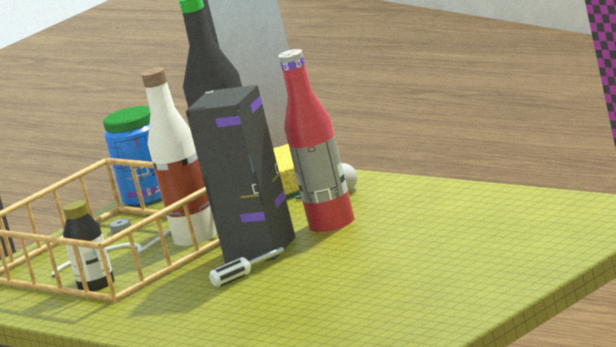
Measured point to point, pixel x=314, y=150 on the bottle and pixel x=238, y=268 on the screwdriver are 0.19 m apart.
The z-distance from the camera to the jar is 3.65 m.
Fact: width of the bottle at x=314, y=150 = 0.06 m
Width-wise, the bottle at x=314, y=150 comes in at 0.06 m.
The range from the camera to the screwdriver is 3.38 m.
